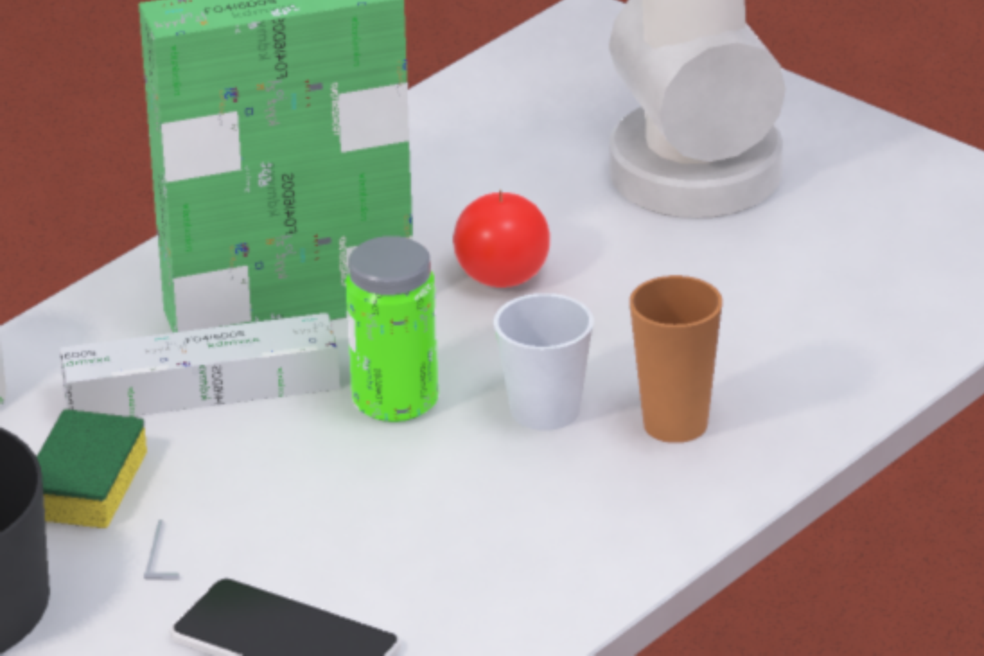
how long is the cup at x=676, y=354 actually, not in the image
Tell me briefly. 0.12 m or so.
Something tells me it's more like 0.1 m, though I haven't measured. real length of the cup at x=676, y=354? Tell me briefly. Approximately 0.12 m.
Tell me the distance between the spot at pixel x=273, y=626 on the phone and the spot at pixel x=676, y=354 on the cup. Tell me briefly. That's roughly 0.35 m.
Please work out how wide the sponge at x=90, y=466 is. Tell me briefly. It's about 0.07 m across.
